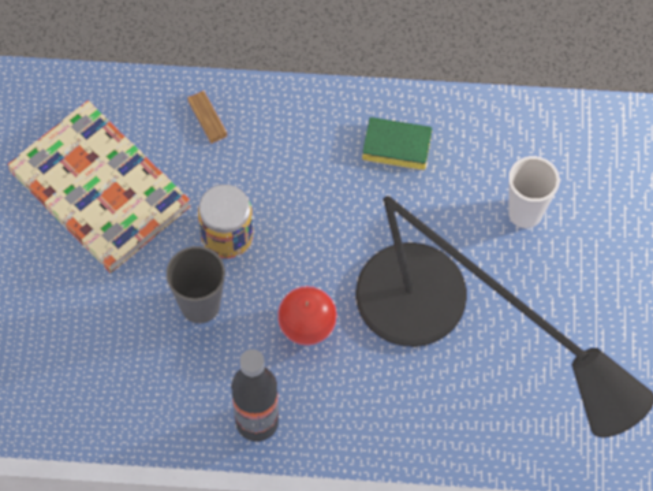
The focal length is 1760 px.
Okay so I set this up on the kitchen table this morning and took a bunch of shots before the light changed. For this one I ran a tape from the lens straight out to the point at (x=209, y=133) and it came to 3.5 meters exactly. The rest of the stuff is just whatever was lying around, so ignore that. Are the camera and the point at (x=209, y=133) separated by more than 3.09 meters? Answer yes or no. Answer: Yes.
